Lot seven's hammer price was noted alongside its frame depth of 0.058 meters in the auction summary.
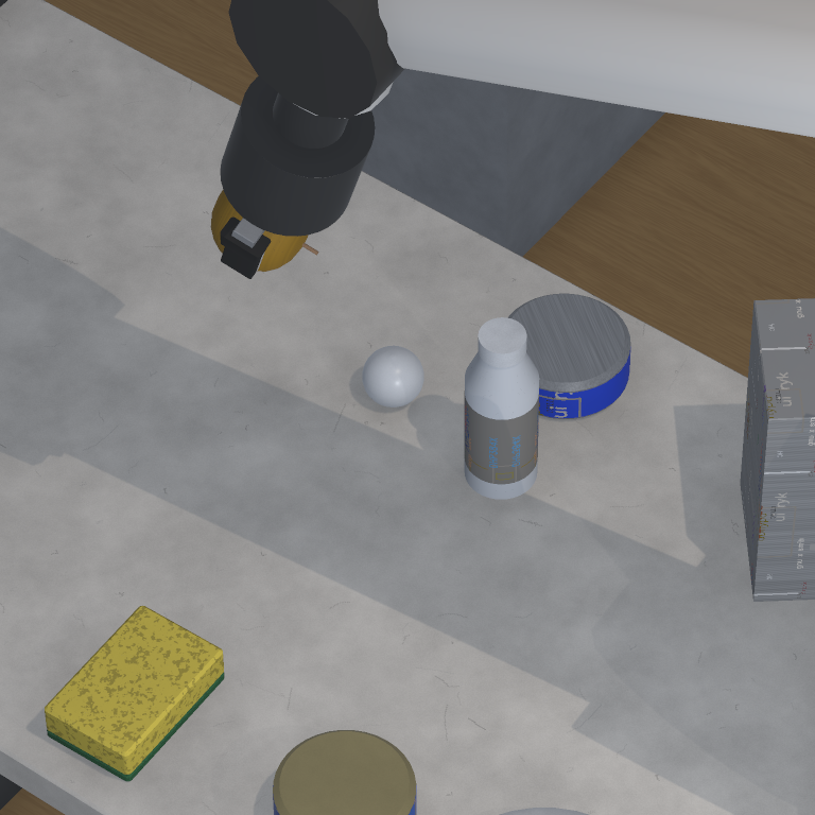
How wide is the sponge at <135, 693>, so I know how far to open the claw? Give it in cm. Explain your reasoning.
Distance ≈ 266.6 cm
Edges: (93, 654), (176, 730)
Apparent span = sqrt((176 - 93)^2 + (730 - 654)^2) = 113 px
Focal length ≈ 4410 px
Actual span = distance * apparent span / focal length = 266.6 * 113 / 4410 = 6.8 cm
